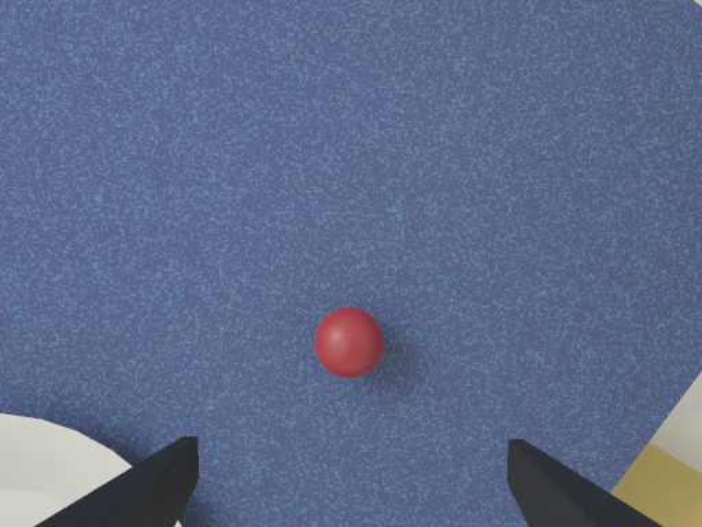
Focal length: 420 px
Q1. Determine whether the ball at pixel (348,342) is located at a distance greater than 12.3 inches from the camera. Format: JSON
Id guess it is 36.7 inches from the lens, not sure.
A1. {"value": false}

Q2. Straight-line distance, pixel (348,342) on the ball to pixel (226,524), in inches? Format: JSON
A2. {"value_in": 5.8}

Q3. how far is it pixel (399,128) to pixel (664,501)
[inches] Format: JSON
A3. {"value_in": 18.3}

